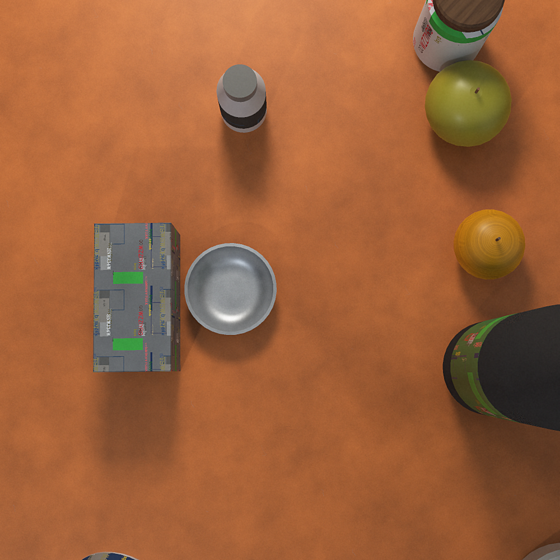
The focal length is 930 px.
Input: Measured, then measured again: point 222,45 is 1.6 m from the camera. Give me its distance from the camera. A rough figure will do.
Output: Depth: 1.6 m.
